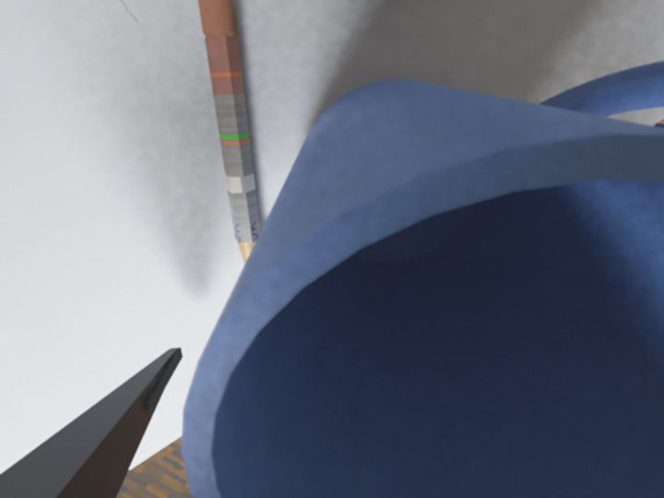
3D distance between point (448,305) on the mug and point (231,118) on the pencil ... 0.091 metres
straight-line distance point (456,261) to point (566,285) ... 0.05 metres
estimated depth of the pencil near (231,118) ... 0.122 metres
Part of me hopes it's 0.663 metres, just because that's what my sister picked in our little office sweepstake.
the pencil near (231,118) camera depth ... 0.122 metres
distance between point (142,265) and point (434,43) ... 0.139 metres
